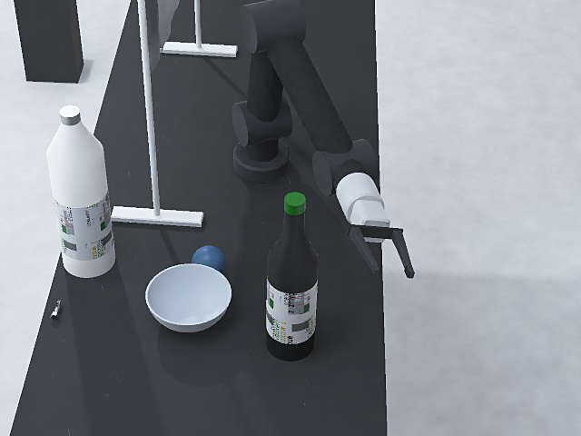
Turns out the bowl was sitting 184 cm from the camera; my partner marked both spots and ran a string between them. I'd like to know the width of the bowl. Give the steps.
Depth = 184.0 cm, as given
Opposite edges: (146, 297), (230, 297)
Size in the image = 230 - 146 = 84 px
Focal length: about 1130 px
True size = depth * size in the image / focal length = 184.0 * 84 / 1130 = 13.7 cm
